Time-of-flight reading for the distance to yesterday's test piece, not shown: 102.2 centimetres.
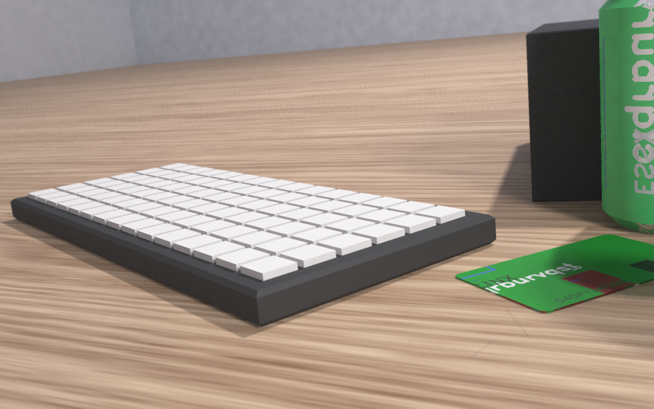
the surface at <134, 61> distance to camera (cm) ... 484.6
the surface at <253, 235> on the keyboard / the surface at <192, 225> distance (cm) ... 4.5
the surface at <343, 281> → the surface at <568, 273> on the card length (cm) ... 8.9
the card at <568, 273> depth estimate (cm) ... 30.2
